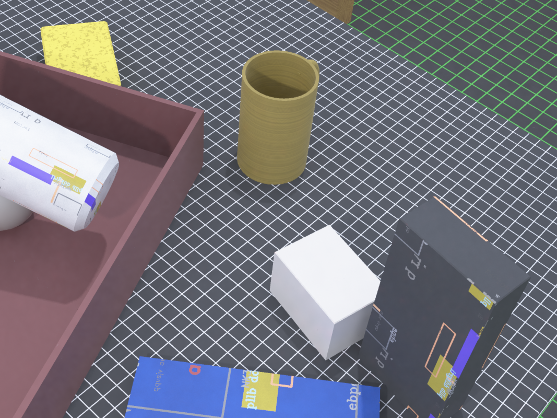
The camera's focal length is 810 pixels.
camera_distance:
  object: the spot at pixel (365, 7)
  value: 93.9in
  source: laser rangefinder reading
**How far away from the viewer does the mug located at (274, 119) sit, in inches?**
29.6in.

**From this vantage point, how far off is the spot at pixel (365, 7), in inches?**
93.9in.

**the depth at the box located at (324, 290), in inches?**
26.3in.

